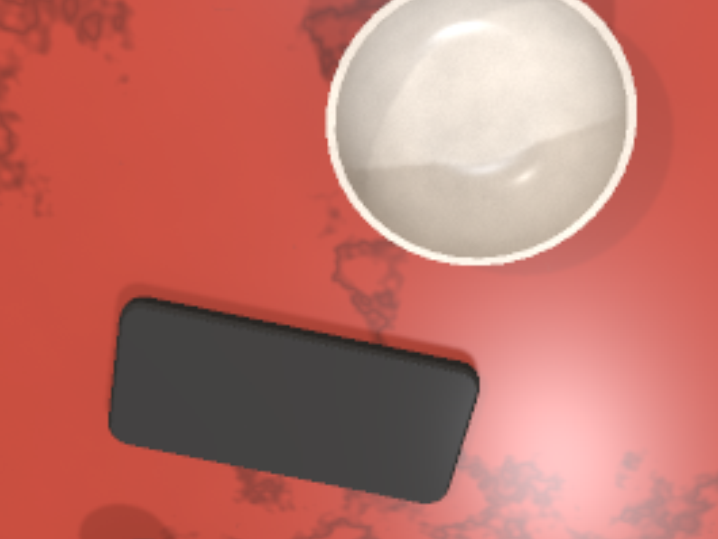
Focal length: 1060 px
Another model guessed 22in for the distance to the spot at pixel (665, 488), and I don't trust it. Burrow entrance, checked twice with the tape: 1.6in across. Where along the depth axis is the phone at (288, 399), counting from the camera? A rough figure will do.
That's 17in.
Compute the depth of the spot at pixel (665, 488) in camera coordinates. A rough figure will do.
18in, roughly.
